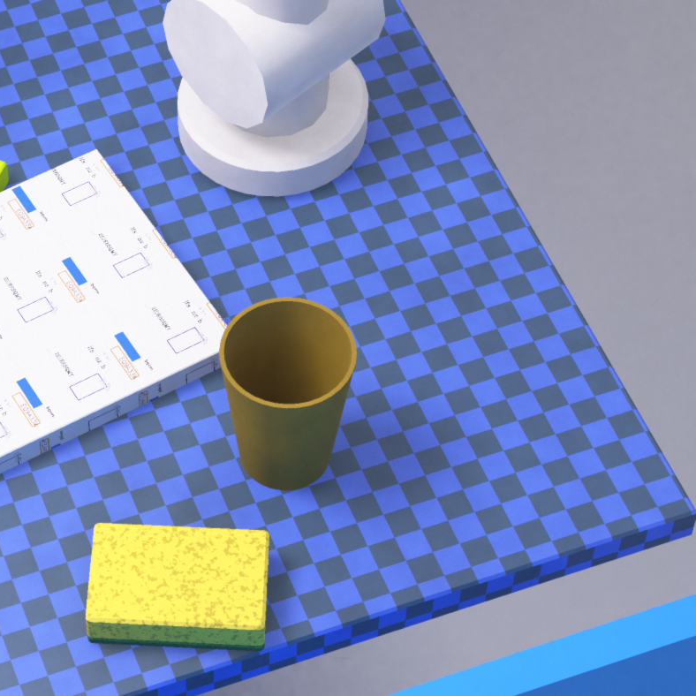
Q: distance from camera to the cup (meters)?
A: 1.59 meters.
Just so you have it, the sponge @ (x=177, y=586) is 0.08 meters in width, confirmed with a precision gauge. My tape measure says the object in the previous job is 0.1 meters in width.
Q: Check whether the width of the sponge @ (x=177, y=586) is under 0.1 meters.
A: Yes.
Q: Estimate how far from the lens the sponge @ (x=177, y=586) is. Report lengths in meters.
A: 1.59 meters.
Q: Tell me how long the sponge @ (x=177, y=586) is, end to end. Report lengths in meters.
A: 0.12 meters.
